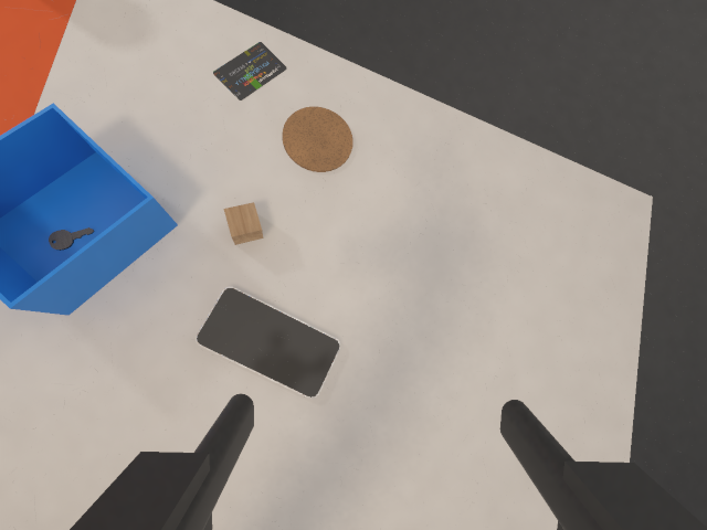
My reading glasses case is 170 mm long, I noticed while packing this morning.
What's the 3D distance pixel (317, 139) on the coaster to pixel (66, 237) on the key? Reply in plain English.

Straight line: 314 mm.

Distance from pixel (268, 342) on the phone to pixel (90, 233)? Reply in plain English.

Looks like 233 mm.

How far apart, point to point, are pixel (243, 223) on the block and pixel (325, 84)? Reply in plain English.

The distance is about 248 mm.

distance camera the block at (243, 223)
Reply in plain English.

The camera is 395 mm from the block at (243, 223).

